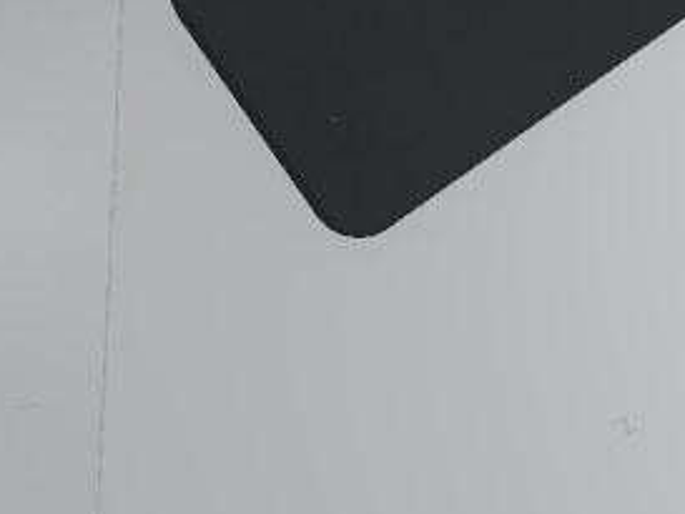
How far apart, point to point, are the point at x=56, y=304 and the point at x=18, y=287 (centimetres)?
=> Around 0.9 centimetres.
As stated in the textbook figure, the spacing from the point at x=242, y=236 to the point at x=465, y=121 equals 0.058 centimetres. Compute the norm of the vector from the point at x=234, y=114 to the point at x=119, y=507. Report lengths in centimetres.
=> Around 9 centimetres.
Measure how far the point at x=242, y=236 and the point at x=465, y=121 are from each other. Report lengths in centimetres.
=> About 5.4 centimetres, going by the photo. Is 0.058 centimetres a typo?
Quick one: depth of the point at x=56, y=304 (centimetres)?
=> Around 25.5 centimetres.
